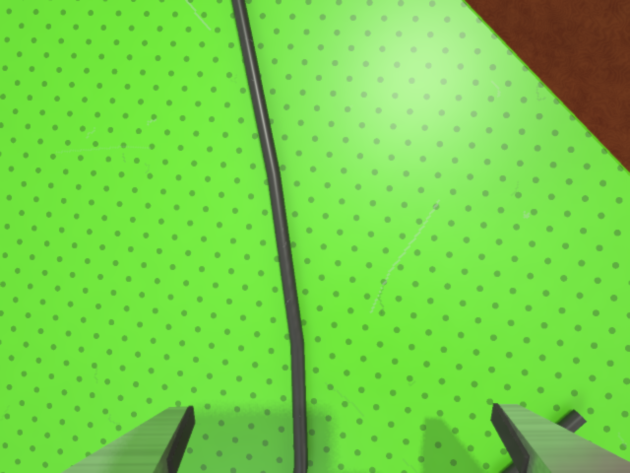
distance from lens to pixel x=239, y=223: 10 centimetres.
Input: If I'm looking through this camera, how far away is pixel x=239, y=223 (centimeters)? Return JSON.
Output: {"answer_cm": 10}
